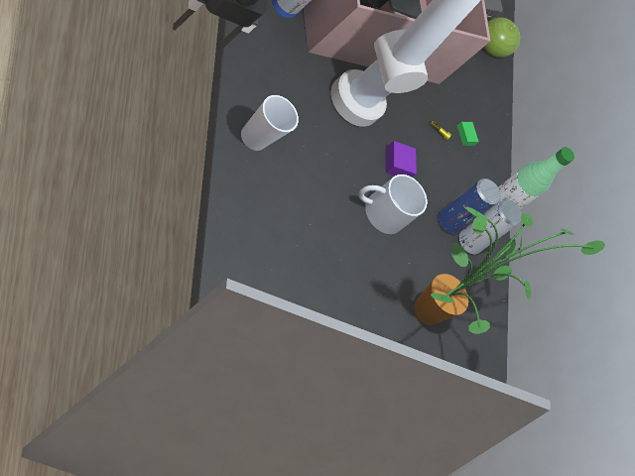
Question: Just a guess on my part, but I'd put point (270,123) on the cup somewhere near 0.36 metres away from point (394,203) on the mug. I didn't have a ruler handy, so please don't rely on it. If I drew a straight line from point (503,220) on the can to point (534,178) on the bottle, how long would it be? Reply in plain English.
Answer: My estimate is 0.12 metres.

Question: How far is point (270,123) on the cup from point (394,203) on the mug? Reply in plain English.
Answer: I get 0.28 metres.

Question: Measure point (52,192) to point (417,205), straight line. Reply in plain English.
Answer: 0.84 metres or so.

